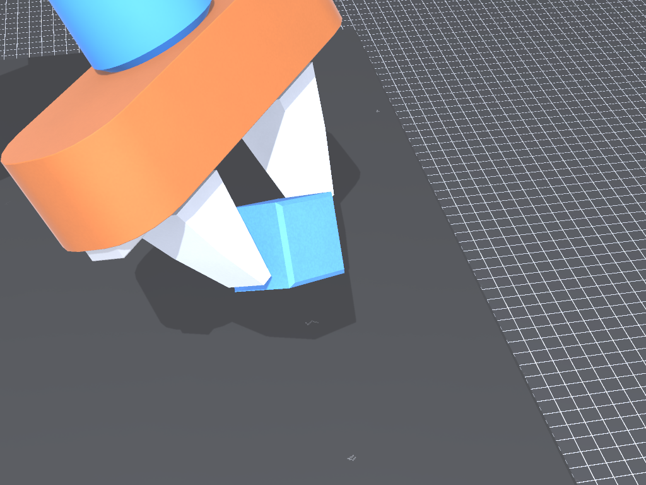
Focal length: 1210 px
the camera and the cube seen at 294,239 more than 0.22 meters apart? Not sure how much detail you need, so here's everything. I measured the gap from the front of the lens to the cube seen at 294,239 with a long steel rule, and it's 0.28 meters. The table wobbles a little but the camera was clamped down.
yes
